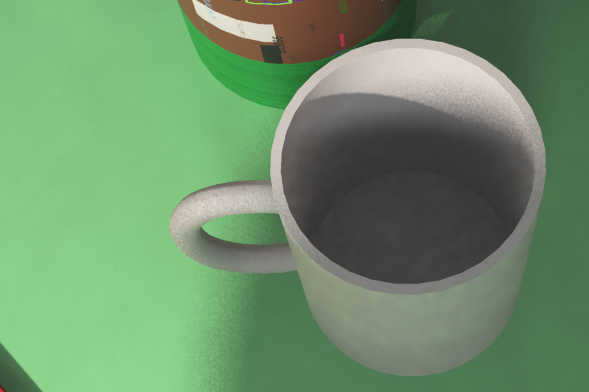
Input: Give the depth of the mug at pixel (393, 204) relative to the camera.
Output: 0.476 metres
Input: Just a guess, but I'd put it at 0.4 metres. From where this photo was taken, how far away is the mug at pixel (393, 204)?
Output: 0.476 metres
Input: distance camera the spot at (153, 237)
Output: 0.484 metres
